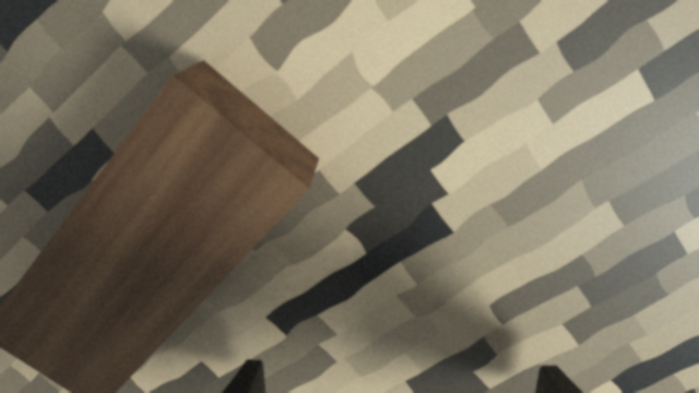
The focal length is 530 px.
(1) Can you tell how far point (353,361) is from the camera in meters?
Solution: 0.165
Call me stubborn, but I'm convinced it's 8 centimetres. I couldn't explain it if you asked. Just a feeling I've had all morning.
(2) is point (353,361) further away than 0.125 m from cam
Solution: yes
